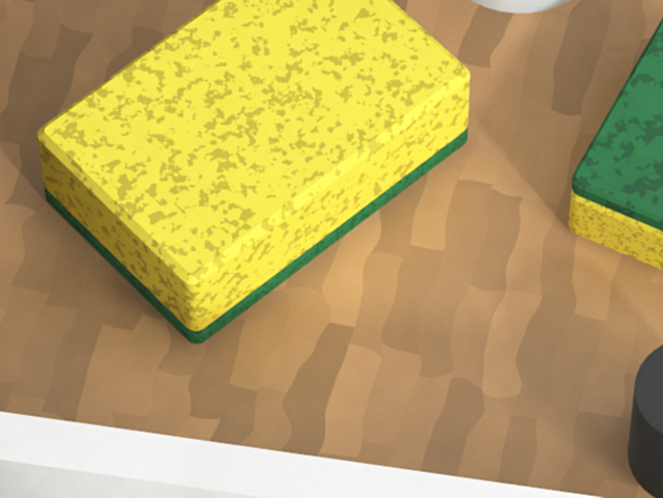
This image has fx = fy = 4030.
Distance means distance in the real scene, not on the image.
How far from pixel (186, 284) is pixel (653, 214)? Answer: 12.7 centimeters
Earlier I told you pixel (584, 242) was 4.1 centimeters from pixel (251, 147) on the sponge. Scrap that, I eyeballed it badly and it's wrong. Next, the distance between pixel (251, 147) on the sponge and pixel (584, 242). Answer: 9.8 centimeters
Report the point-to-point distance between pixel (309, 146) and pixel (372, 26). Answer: 4.3 centimeters
